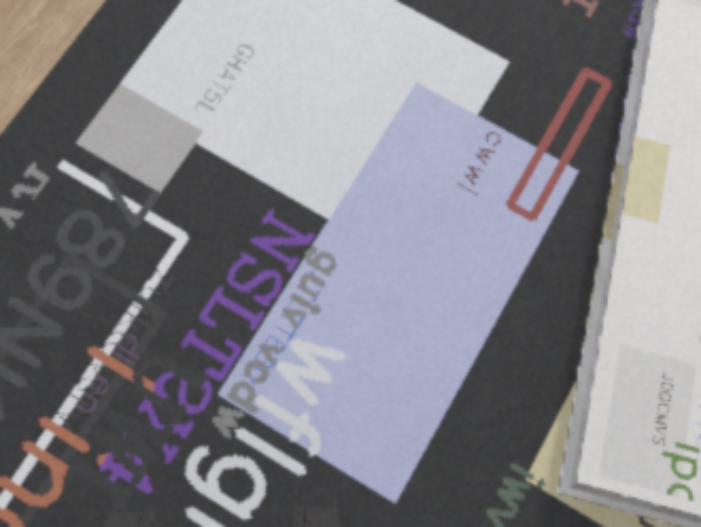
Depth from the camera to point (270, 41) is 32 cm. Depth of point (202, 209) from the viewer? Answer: 30 cm
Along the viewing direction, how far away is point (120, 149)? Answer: 31 cm
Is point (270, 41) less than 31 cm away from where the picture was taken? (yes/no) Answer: no
